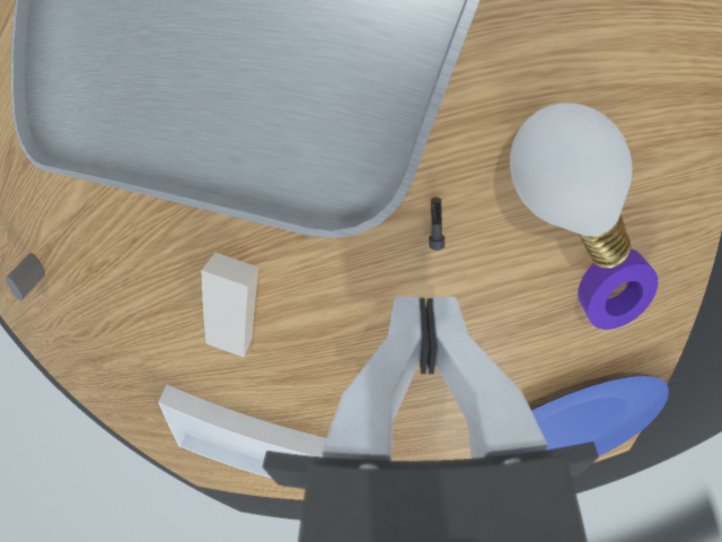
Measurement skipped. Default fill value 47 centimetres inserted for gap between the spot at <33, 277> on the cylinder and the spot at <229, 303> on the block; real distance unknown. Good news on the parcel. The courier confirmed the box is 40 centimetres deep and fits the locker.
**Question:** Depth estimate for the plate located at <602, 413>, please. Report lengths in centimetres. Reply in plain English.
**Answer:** In camera coordinates, the plate located at <602, 413> has a depth of 28.8 cm.

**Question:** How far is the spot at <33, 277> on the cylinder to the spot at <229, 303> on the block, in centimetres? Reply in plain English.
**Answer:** Straight-line distance, the spot at <33, 277> on the cylinder to the spot at <229, 303> on the block: 27.8 cm.

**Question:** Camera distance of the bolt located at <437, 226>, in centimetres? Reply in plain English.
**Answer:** The camera is separated from the bolt located at <437, 226> by 17.2 cm.

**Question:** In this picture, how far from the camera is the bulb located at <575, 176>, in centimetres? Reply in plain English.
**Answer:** The range from the camera to the bulb located at <575, 176> is 10 cm.

